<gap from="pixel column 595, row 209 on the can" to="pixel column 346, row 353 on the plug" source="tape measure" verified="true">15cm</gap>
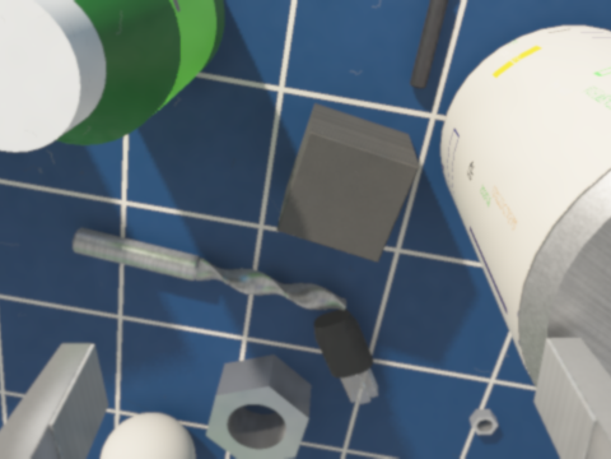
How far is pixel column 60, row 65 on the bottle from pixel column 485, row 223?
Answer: 9.8cm
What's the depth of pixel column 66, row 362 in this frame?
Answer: 10.6cm
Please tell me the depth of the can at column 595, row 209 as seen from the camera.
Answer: 10.2cm
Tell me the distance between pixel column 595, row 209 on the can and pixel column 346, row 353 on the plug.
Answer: 15cm
